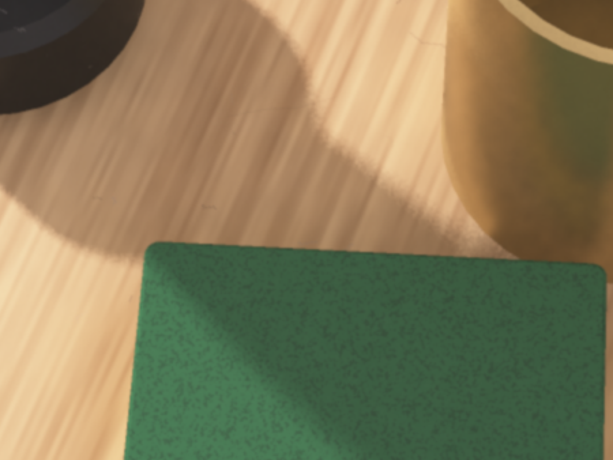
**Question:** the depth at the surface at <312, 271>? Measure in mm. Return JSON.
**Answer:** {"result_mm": 504}

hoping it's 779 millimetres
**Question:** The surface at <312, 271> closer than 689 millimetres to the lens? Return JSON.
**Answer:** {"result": true}

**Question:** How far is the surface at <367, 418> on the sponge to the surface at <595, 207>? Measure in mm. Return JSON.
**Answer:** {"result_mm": 67}

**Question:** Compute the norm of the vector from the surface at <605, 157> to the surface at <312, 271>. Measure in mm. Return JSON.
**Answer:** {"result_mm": 69}

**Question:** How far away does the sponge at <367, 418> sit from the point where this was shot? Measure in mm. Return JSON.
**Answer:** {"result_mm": 490}

